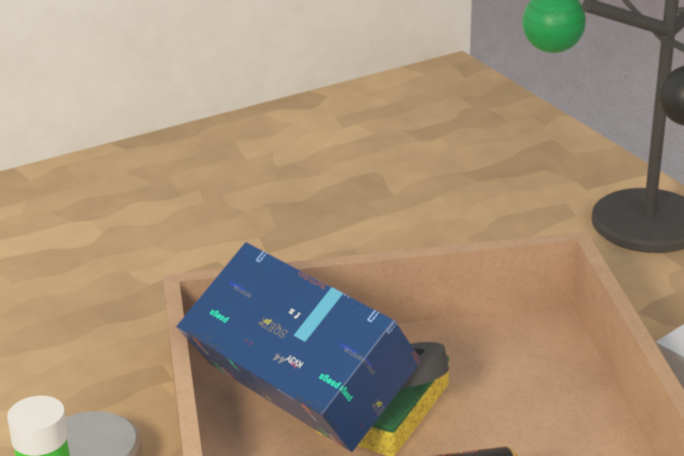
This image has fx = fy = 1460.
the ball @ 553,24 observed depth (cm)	150.8
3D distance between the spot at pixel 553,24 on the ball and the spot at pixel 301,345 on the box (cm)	52.5
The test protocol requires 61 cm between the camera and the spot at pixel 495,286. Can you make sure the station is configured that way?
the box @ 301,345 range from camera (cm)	116.2
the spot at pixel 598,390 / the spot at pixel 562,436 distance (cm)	7.4
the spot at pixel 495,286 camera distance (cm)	137.4
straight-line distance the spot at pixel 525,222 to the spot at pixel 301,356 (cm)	46
